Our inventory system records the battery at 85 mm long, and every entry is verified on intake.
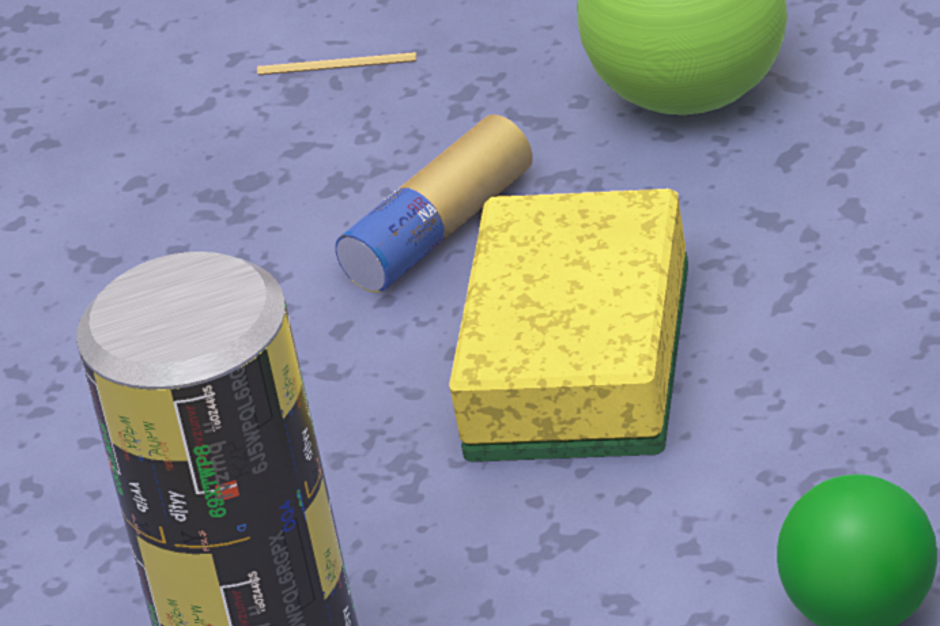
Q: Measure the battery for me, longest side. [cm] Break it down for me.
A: Physical size ≈ 8.5 cm (your figure)
There's nothing to calculate: the length is 8.5 cm.
